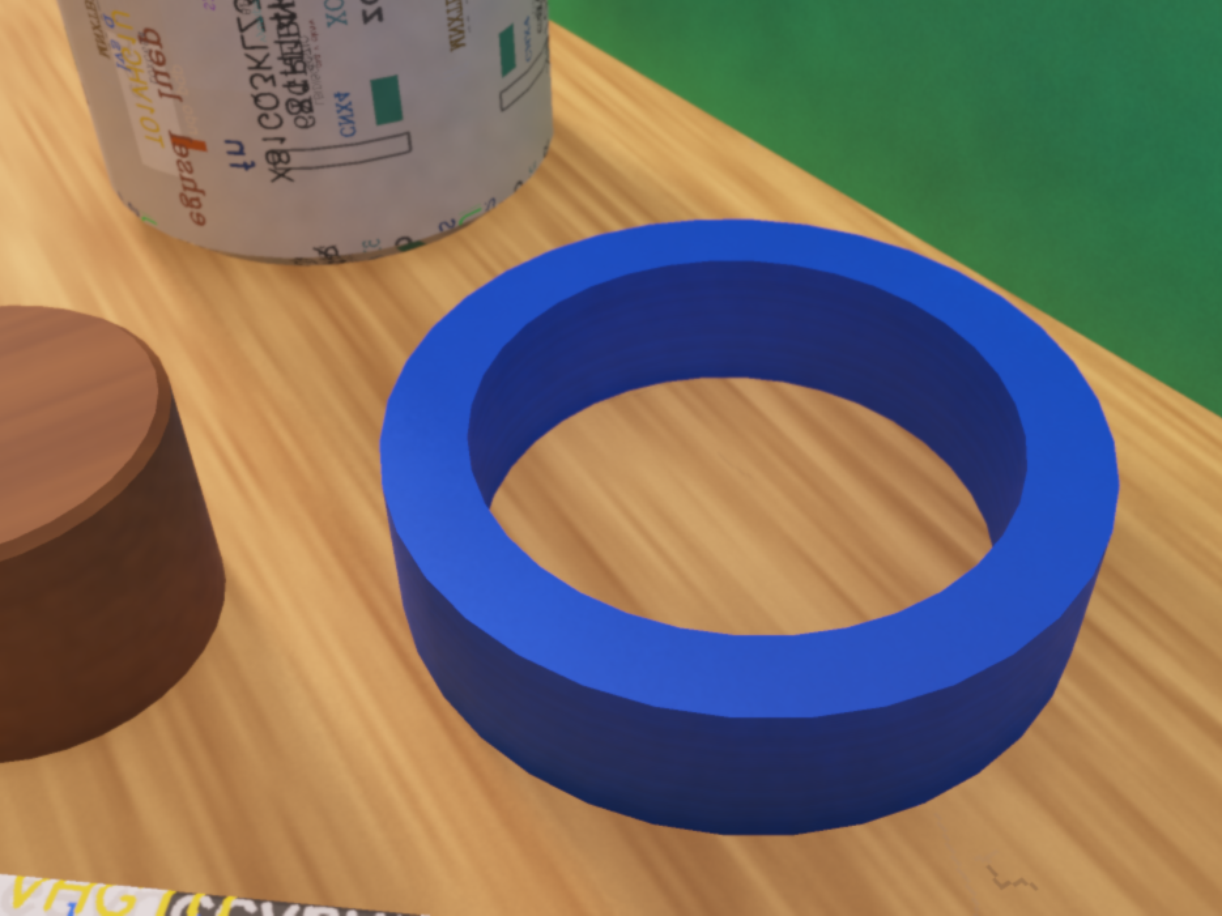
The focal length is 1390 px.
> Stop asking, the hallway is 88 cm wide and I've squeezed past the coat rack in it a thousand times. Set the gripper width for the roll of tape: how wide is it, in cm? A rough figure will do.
around 9 cm
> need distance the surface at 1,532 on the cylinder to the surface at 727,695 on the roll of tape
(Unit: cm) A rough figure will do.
around 8 cm
